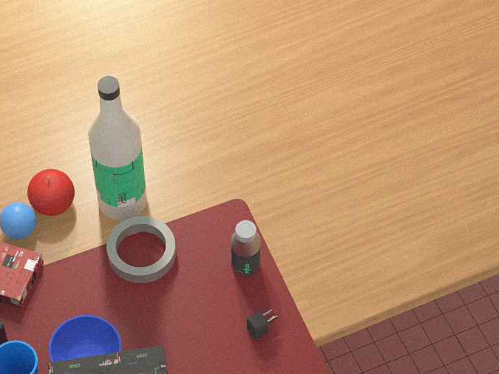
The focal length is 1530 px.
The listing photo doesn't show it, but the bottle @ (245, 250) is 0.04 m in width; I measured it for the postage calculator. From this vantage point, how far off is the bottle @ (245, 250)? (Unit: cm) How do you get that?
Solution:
True size = 4.0 cm, as given
Edge pixels: (231, 249), (259, 249)
Apparent size = 259 - 231 = 28 px
Distance = focal length × true size / apparent size = 1530 × 4.0 / 28 = 218.6 cm
